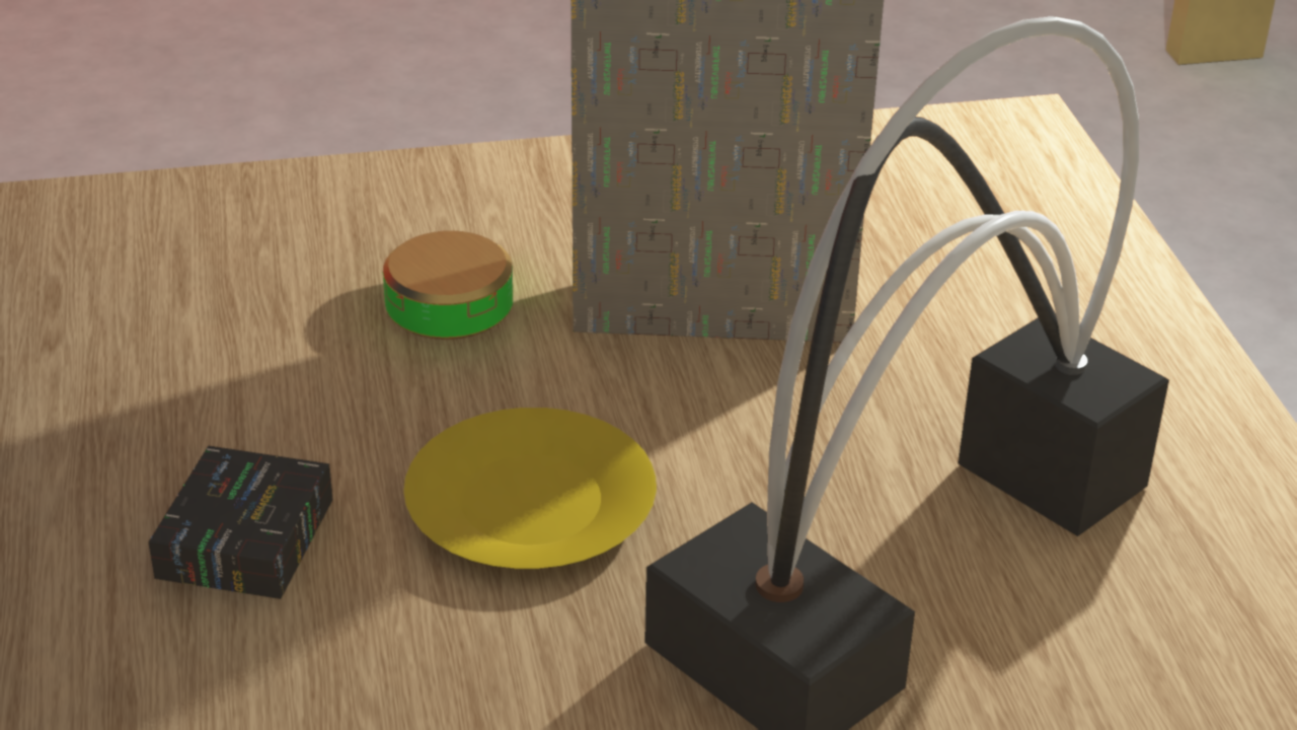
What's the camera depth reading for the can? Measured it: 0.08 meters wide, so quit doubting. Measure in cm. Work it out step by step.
Physical size ≈ 8.0 cm (as stated)
Edges: (384, 287), (512, 282)
Apparent size = sqrt((512 - 384)^2 + (287 - 282)^2) = 128 px
Focal length ≈ 2070 px
Depth = focal length * physical size / apparent size = 2070 * 8.0 / 128 = 129.4 cm
